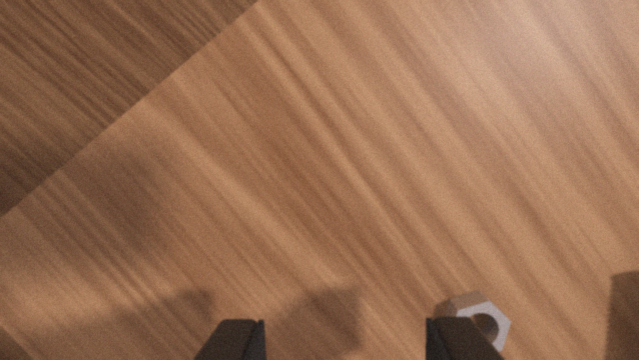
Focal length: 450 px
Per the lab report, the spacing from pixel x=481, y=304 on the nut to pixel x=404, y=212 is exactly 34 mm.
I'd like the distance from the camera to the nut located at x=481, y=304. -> The camera is 130 mm from the nut located at x=481, y=304.
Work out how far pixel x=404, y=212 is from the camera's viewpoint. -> Depth: 135 mm.
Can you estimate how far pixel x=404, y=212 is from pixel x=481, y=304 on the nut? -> That's given as 34 mm.
